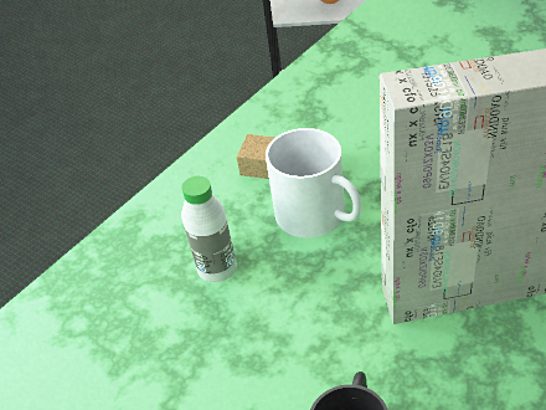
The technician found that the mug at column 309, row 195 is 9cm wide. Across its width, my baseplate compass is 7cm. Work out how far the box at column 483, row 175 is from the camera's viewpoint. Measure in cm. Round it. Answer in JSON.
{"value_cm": 73}
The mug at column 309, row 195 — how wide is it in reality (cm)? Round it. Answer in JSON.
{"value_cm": 9}
